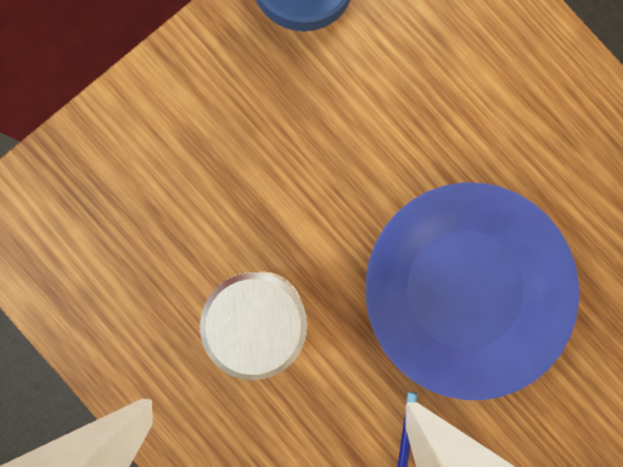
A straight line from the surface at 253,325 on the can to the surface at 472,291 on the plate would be 21.4cm long.
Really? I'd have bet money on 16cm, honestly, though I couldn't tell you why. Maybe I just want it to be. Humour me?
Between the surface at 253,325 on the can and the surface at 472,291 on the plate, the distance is 21.4cm.
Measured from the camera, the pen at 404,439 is 43.7cm away.
